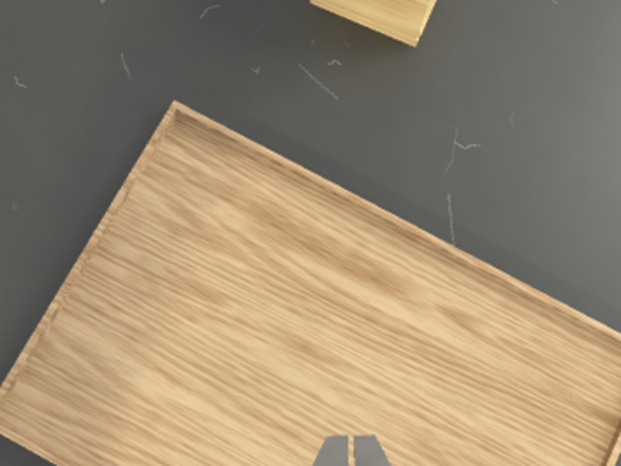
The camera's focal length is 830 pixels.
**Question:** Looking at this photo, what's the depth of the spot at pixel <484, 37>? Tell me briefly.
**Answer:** Somewhere near 17.4 in.

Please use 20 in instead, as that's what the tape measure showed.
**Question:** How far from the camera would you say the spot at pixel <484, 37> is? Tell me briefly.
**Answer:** The answer is 20 in.

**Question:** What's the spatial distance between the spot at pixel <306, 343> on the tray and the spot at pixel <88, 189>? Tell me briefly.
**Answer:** Straight line: 6.2 in.

